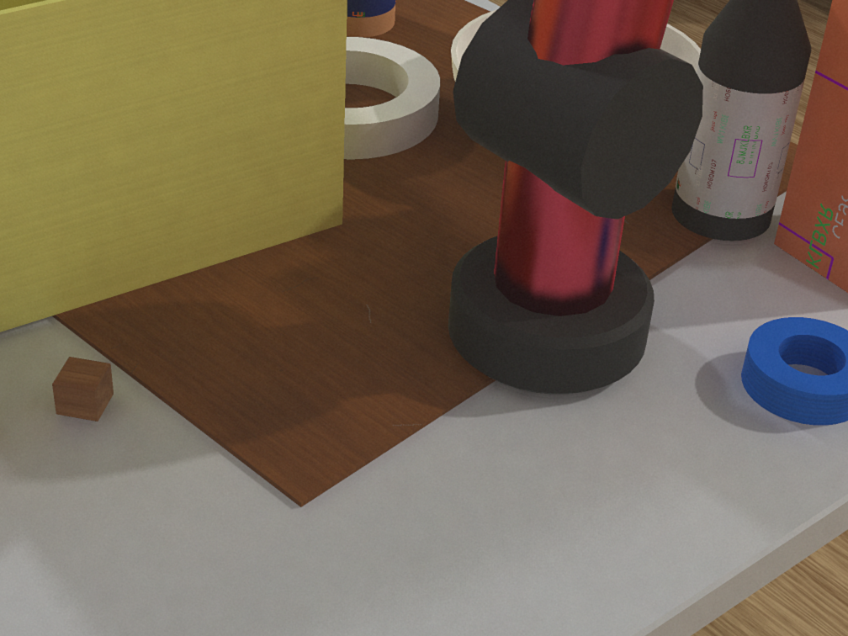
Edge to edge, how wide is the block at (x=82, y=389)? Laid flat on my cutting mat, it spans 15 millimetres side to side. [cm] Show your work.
Actual size ≈ 1.5 cm, as given
No estimate is needed, so the answer is 1.5 cm.
